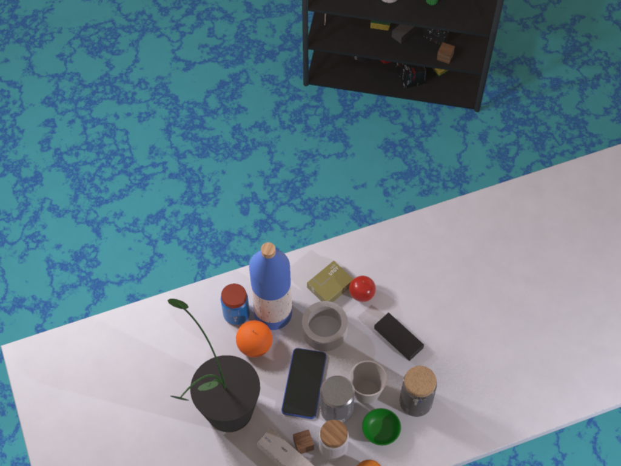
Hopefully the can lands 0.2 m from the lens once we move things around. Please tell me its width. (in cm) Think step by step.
Distance ≈ 234.2 cm
Opposite edges: (320, 399), (353, 399)
Size in pixels = 353 - 320 = 33 px
Focal length ≈ 1100 px
Actual size = distance · size in pixels / focal length = 234.2 · 33 / 1100 = 7.0 cm
